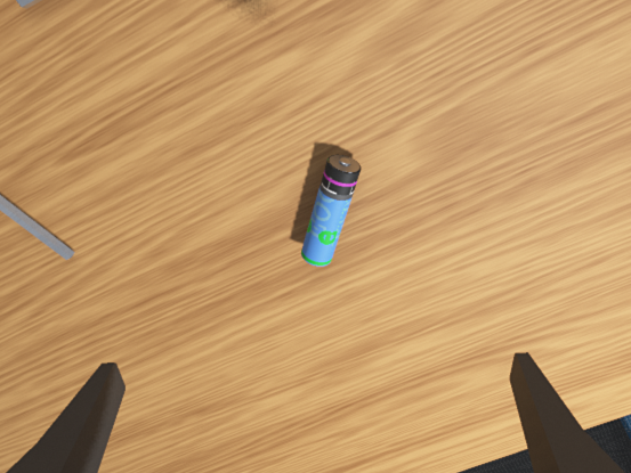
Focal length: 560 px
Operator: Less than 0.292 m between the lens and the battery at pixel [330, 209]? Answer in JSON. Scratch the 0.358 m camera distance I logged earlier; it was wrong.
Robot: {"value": true}
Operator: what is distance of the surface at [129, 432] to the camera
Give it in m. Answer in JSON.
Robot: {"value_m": 0.346}
